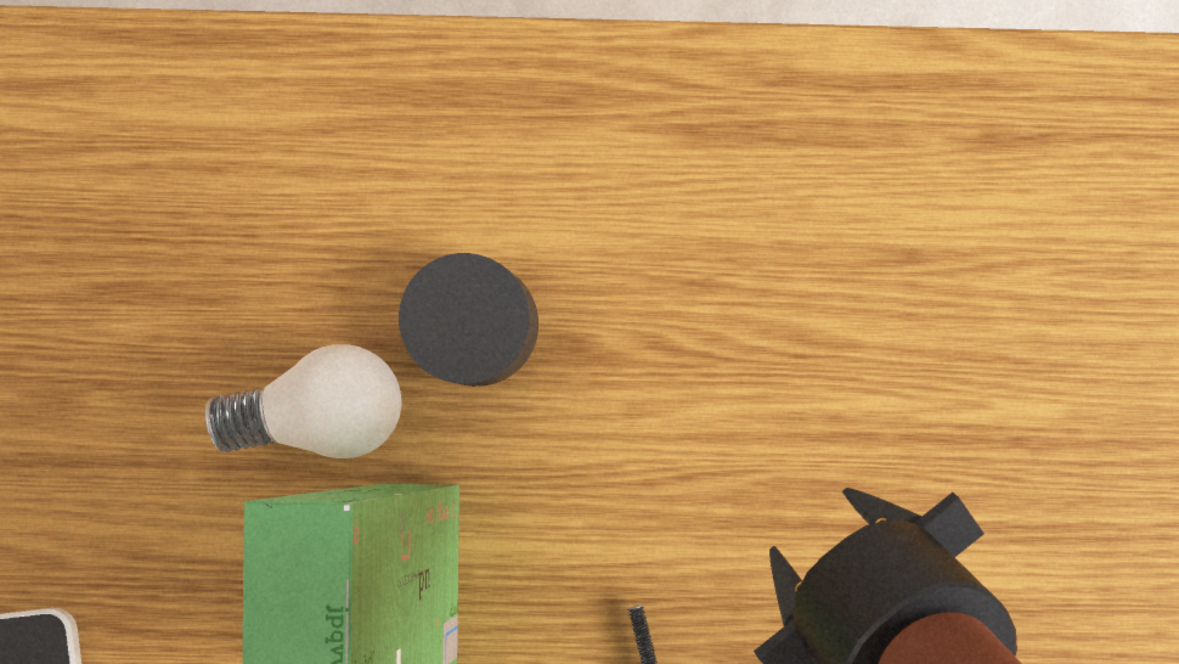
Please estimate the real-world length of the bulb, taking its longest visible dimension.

around 8.4 cm

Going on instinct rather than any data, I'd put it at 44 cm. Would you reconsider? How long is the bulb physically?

Maybe 8.4 cm.

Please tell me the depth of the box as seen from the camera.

I'd estimate 42.8 cm.

